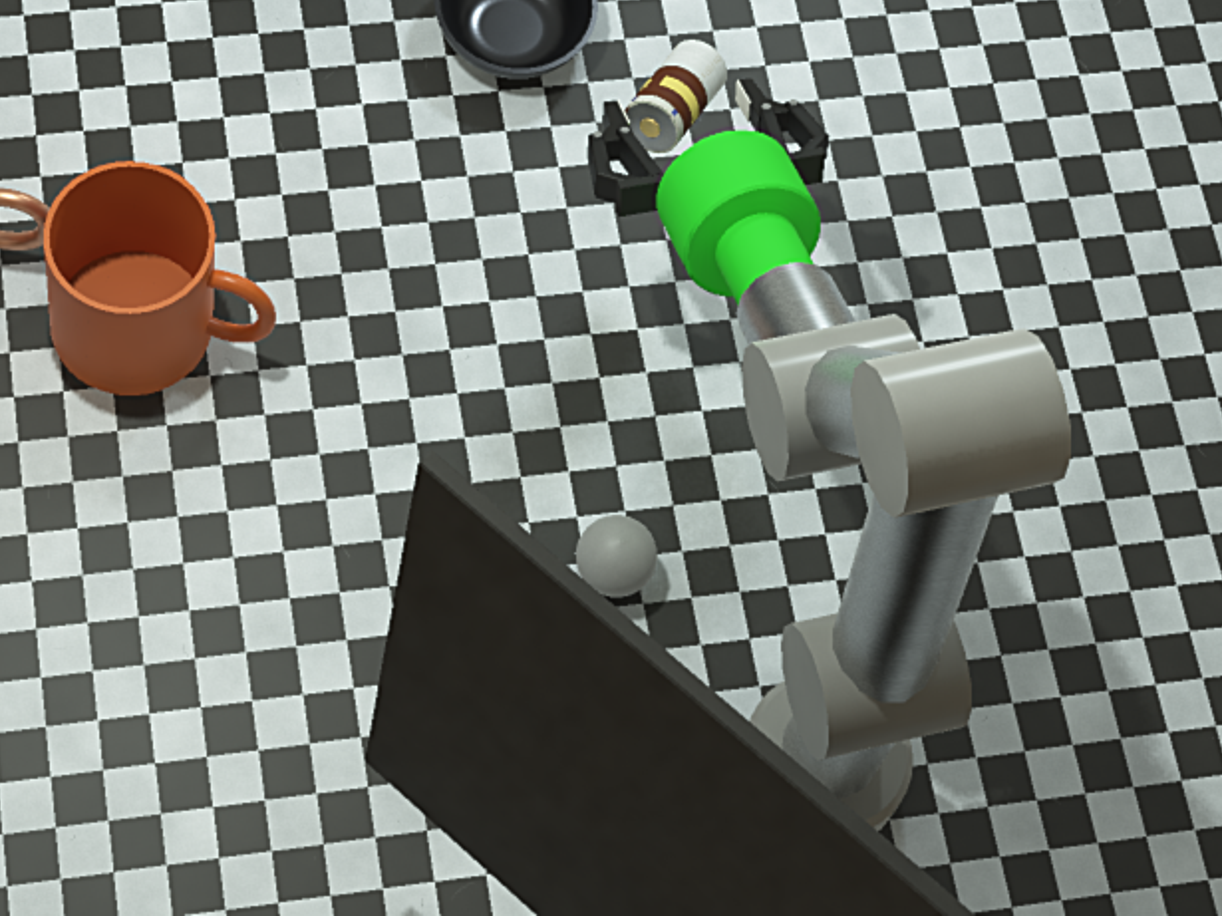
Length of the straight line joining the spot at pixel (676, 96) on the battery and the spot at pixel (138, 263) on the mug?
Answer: 0.32 m.
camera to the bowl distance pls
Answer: 1.81 m.
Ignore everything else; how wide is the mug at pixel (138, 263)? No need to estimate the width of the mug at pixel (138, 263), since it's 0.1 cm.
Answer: It looks closer to 0.1 m, so I'd double-check that 0.1 cm.
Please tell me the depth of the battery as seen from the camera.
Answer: 1.62 m.
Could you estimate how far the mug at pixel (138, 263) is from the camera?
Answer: 1.71 m.
